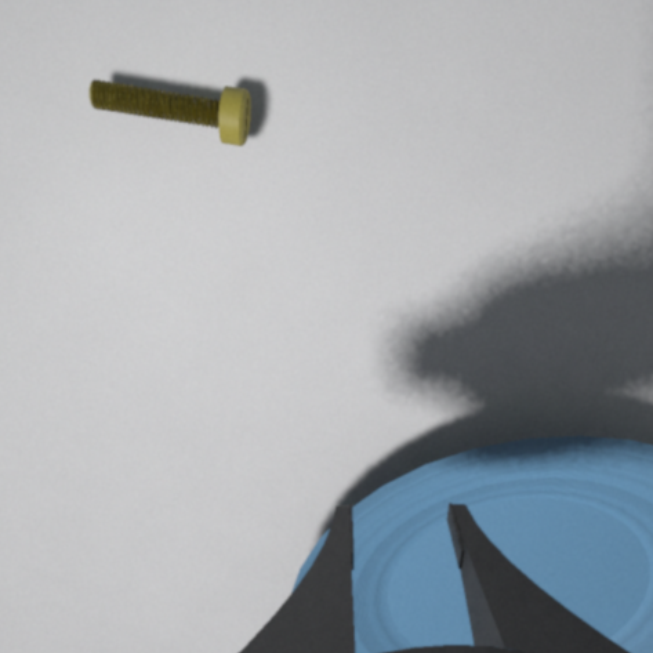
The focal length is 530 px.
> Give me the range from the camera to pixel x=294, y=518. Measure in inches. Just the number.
9
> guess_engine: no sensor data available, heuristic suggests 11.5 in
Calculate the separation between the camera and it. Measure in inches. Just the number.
9
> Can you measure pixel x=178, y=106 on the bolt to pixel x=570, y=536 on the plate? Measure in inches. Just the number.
8.8
